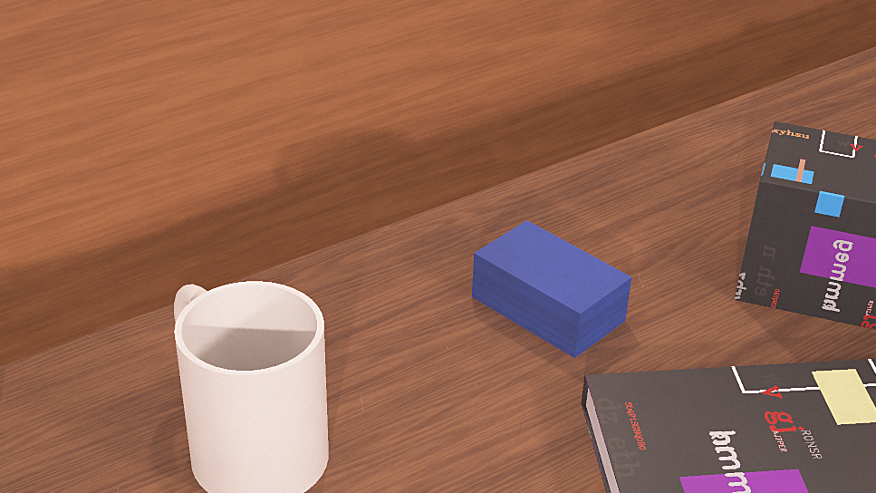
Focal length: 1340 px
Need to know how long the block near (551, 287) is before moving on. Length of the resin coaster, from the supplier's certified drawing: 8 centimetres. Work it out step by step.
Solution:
Distance ≈ 73.3 cm
Endpoints: (482, 248), (617, 325)
Size in pixels = √((617 - 482)² + (325 - 248)²) = 155 px
Actual size = distance · size in pixels / focal length = 73.3 · 155 / 1340 = 8.5 cm
